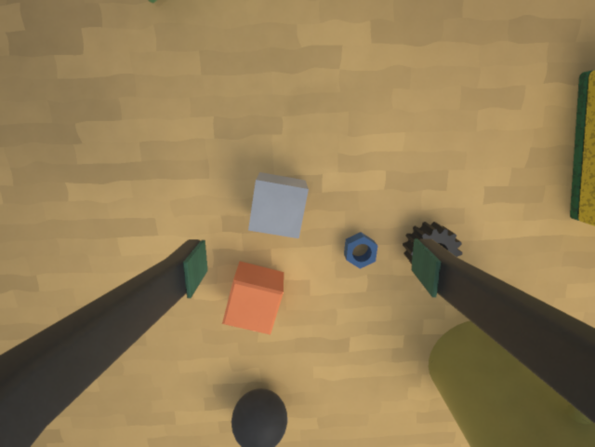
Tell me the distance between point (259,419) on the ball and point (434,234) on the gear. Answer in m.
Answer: Roughly 0.165 meters.
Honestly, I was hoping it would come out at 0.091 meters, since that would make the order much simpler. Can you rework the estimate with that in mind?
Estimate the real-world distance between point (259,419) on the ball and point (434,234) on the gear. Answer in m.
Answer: Roughly 0.165 meters.
